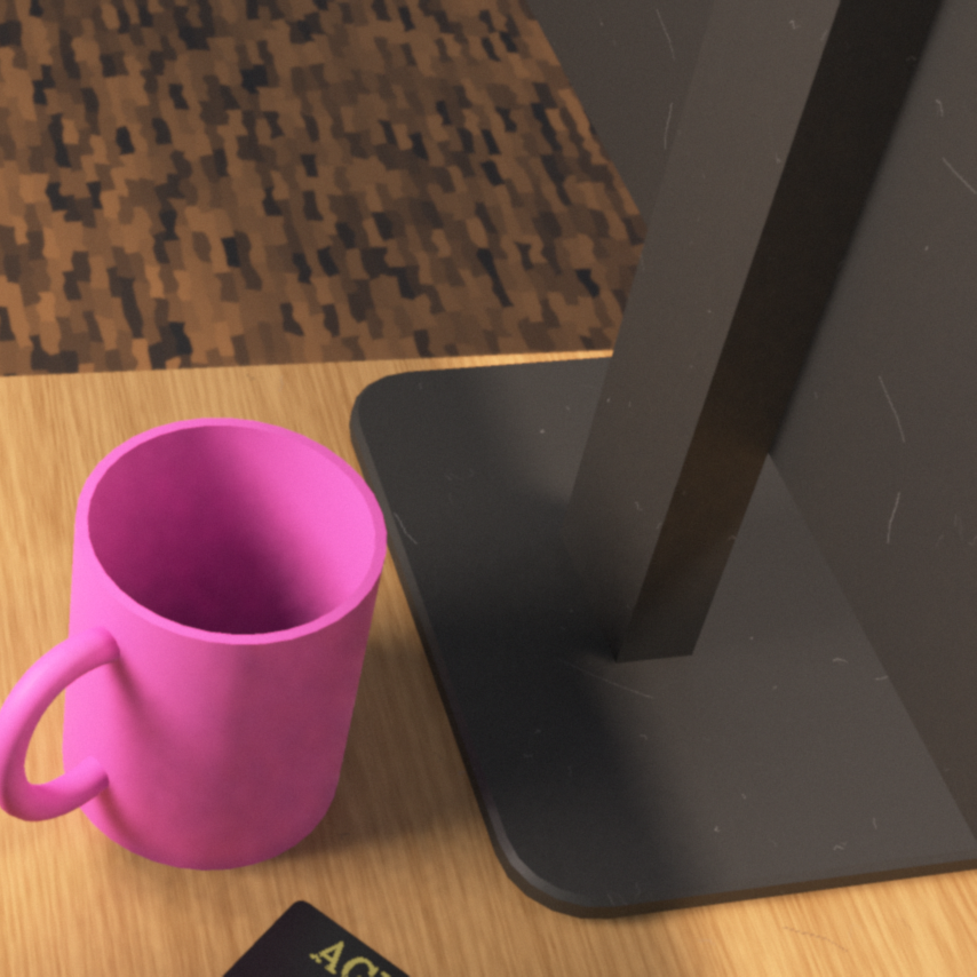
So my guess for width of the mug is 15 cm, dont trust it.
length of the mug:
12 cm.
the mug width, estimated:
8 cm.
